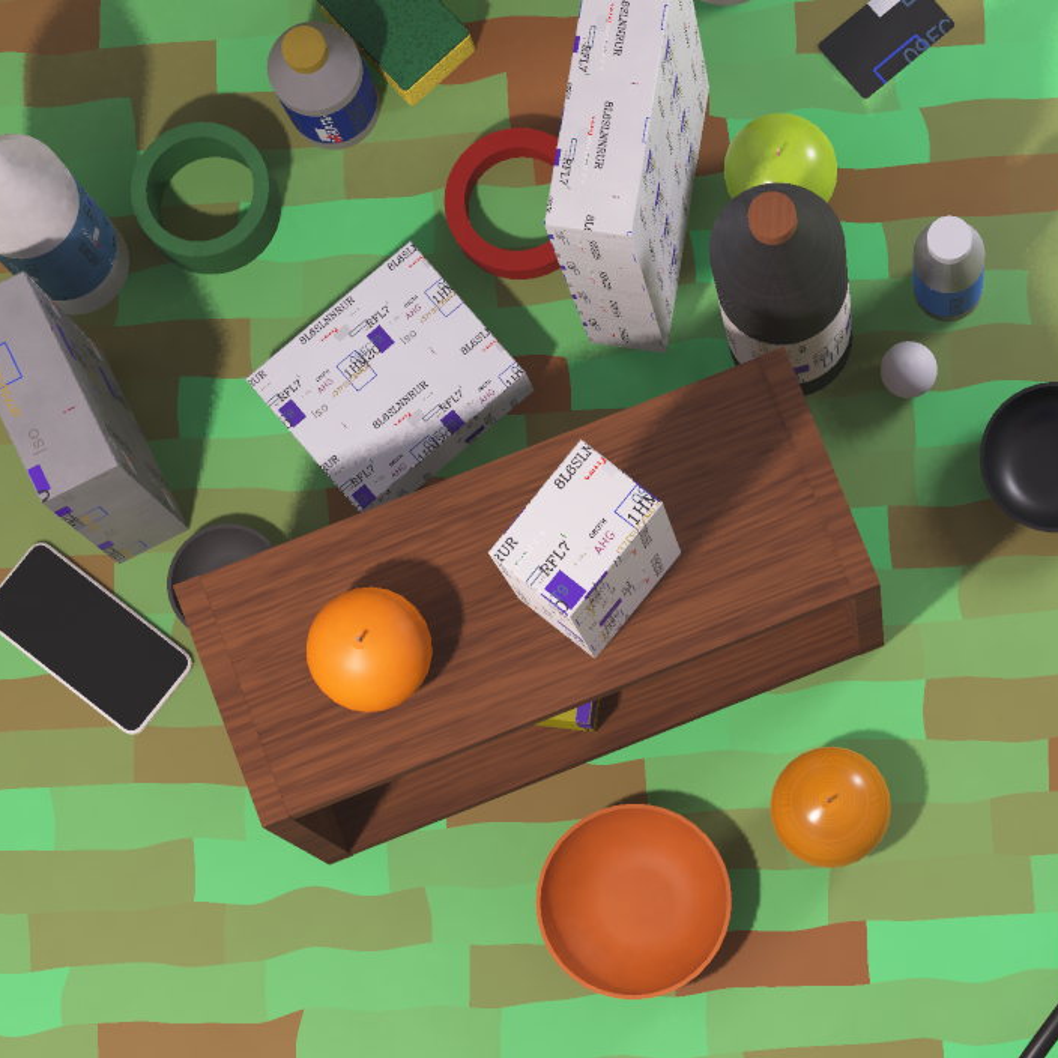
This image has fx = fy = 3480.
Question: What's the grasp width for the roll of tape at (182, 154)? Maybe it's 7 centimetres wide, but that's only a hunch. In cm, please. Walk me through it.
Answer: Depth ≈ 244.1 cm
Endpoints: (149, 236), (263, 160)
Size in the image = √((263 − 149)² + (236 − 160)²) = 137 px
Physical size = depth × size in the image ÷ focal length = 244.1 × 137 ÷ 3480 = 9.6 cm
